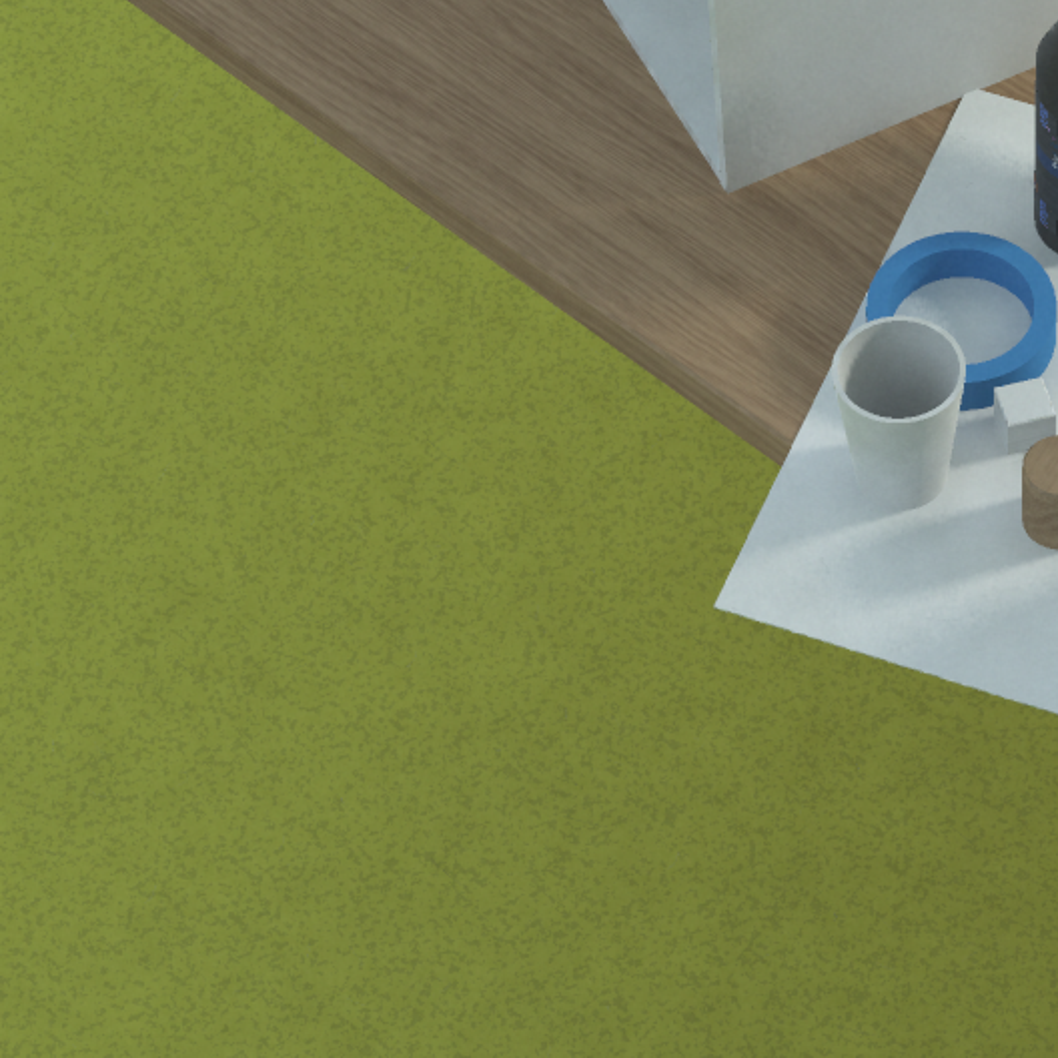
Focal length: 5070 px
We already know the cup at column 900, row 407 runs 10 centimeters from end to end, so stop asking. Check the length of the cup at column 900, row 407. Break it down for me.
Real size: about 10.0 cm (from the question)
Answer: 10.0 cm
